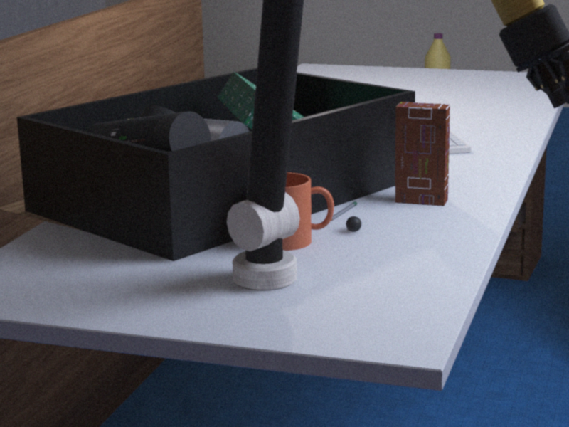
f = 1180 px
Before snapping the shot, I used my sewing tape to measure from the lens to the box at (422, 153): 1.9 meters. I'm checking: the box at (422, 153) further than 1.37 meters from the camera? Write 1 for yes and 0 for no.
1
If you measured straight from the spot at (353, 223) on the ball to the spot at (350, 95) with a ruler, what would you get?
0.4 meters.
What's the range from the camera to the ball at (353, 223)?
1.79 meters.
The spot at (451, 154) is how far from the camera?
2.23 meters.
